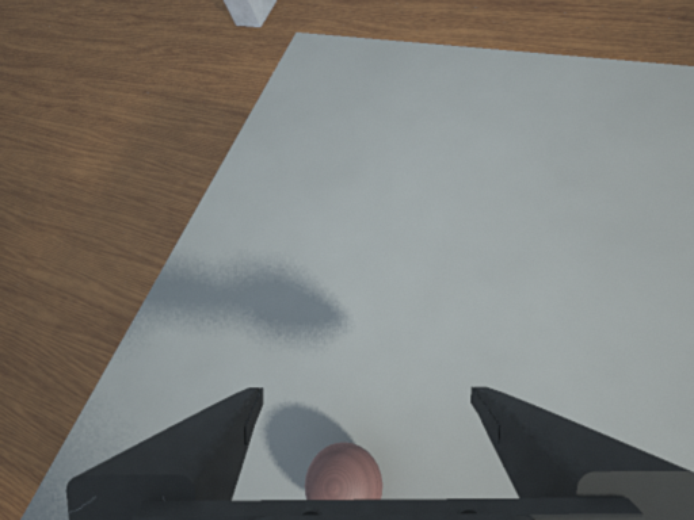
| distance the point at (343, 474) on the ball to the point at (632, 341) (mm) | 170 |
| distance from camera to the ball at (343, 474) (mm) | 194 |
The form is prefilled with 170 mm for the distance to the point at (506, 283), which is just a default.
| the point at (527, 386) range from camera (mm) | 226 |
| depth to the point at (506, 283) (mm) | 251 |
